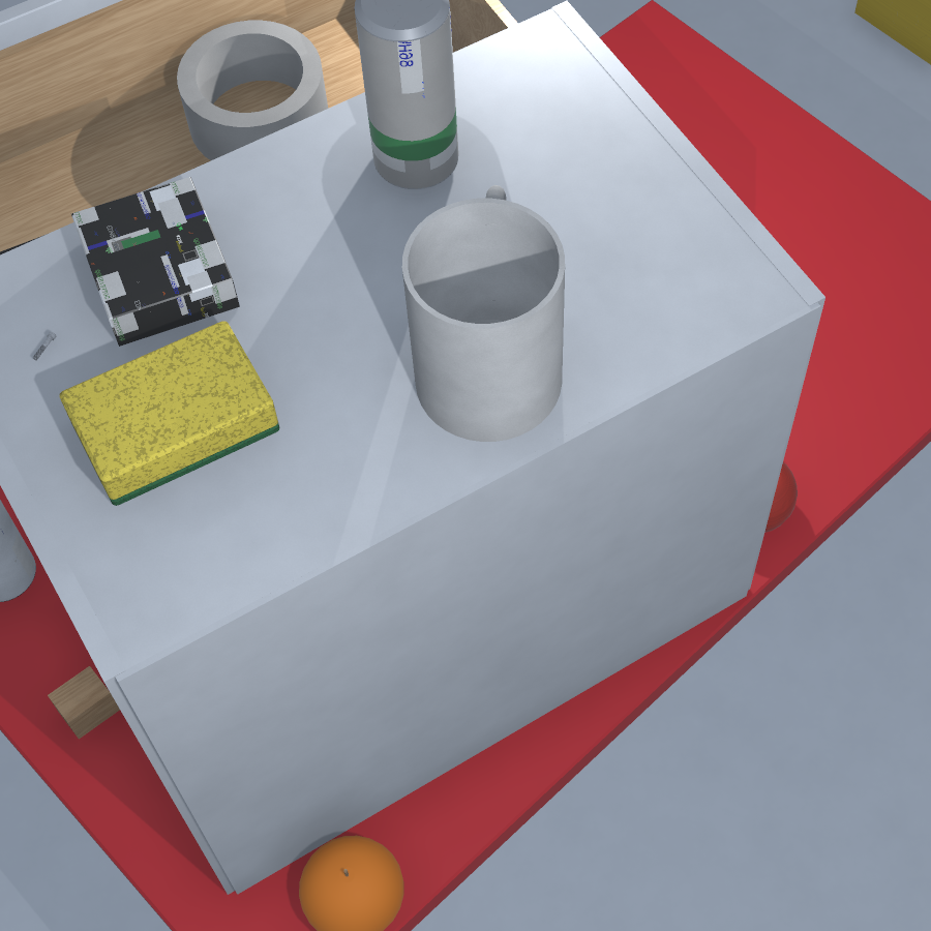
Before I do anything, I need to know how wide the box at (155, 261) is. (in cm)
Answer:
7.2 cm
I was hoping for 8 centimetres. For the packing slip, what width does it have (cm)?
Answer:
7.2 cm
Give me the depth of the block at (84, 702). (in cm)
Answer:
122.7 cm
